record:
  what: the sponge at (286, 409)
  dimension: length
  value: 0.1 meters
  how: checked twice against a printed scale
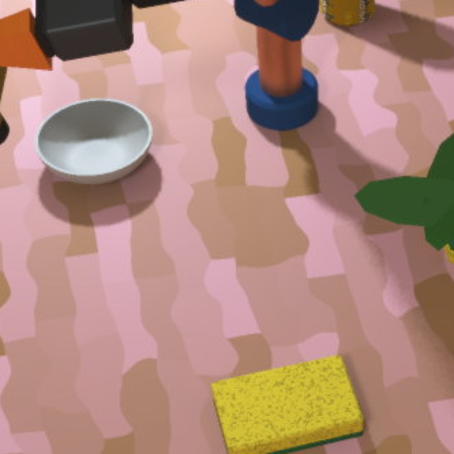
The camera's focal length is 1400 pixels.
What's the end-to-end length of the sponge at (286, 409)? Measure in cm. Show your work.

Real span = 10.0 cm (given)
So the length is 10.0 cm.
